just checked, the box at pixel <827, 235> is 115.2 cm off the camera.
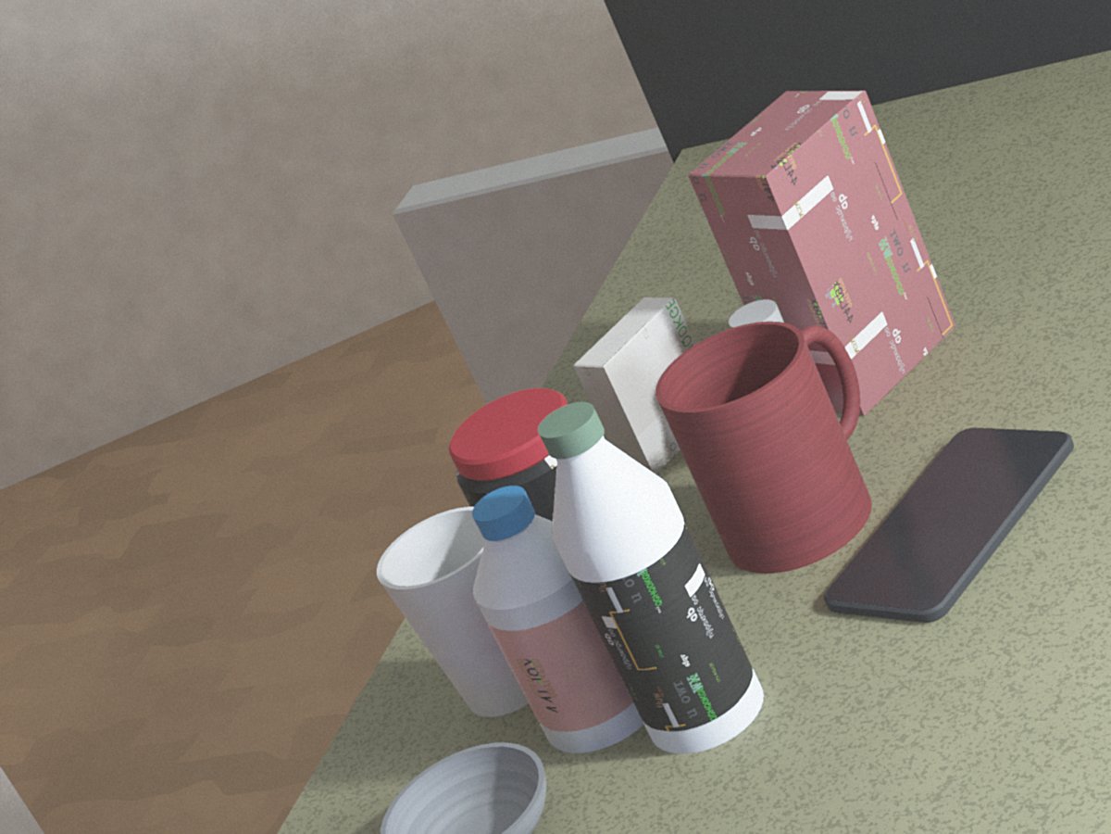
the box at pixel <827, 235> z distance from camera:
115.2 cm
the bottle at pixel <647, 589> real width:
5 cm
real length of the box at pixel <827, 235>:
15.1 cm
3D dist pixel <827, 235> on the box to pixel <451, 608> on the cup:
26.3 cm
